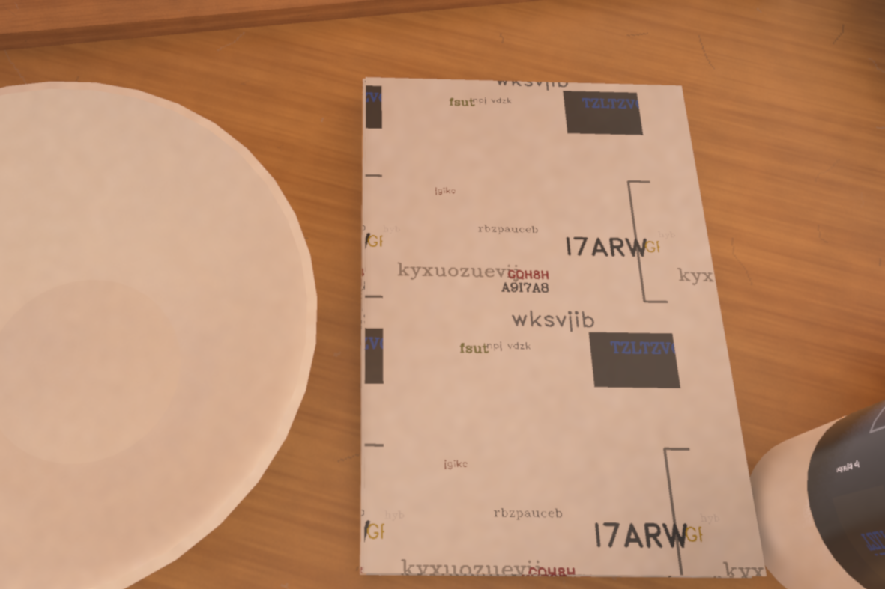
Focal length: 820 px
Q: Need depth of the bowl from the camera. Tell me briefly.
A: It's about 293mm away.
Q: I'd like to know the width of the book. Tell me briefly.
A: 132mm or so.
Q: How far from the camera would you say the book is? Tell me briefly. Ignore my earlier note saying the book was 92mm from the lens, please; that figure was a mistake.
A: 293mm from the camera.
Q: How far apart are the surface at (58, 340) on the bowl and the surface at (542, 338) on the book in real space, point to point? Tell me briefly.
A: Roughly 174mm in a straight line.
